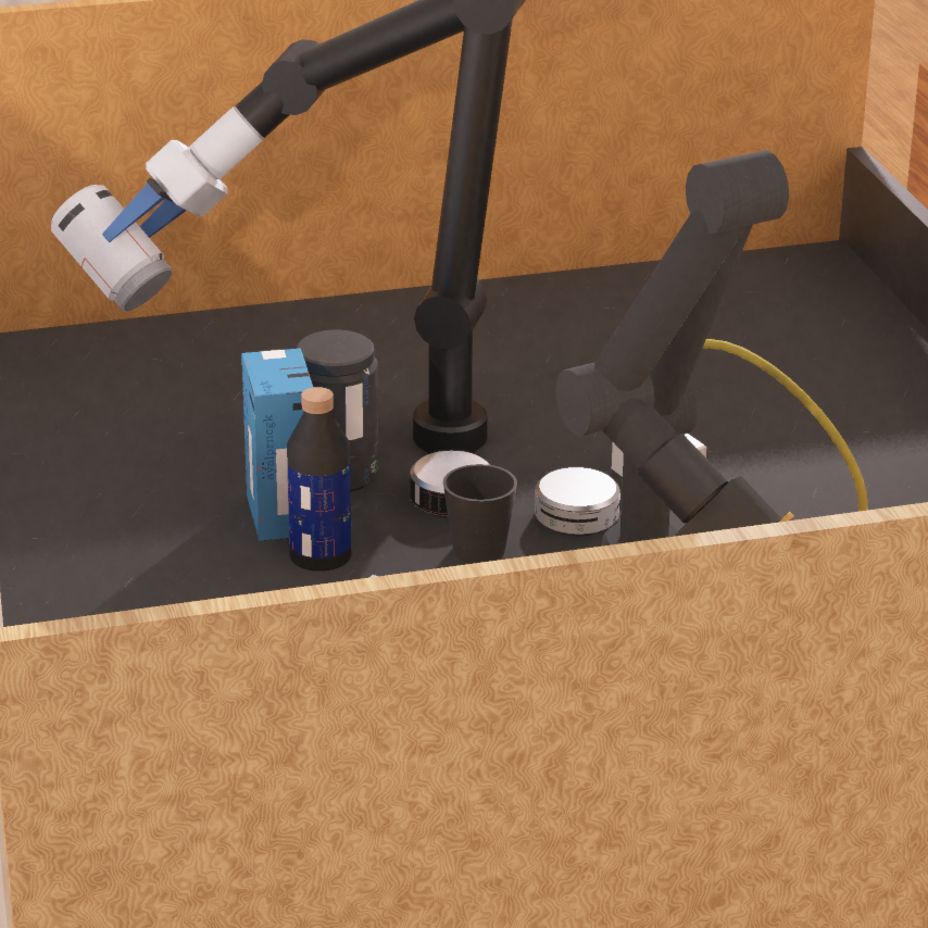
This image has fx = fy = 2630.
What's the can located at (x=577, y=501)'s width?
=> 0.08 m
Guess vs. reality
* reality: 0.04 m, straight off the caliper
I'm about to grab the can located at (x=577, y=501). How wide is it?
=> 0.04 m
